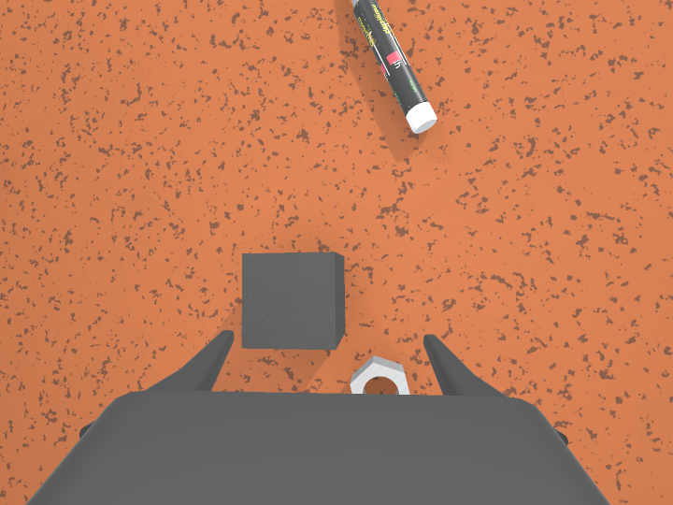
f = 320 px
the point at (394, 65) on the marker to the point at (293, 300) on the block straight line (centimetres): 15.3
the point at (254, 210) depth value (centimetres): 21.9
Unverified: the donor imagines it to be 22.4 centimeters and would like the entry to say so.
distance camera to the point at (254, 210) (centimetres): 21.9
